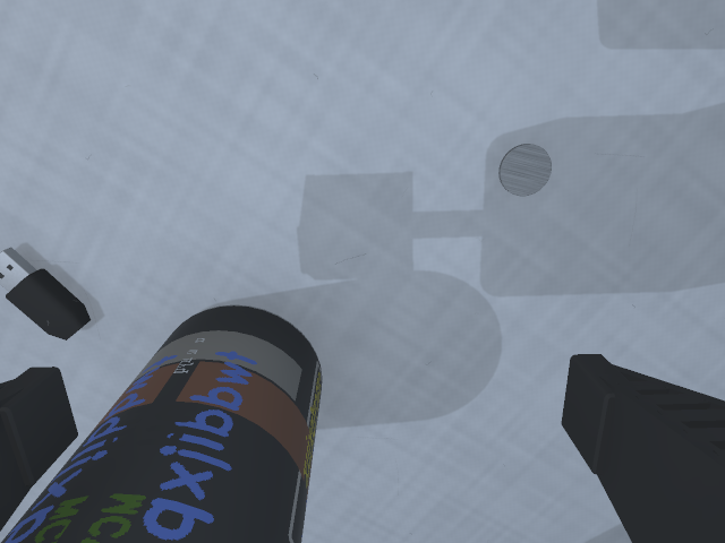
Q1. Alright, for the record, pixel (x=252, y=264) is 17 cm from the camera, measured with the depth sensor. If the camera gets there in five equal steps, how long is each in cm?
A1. 3.4

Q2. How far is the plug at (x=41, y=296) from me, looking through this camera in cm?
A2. 16.3

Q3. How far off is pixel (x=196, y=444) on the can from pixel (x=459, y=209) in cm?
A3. 11.4

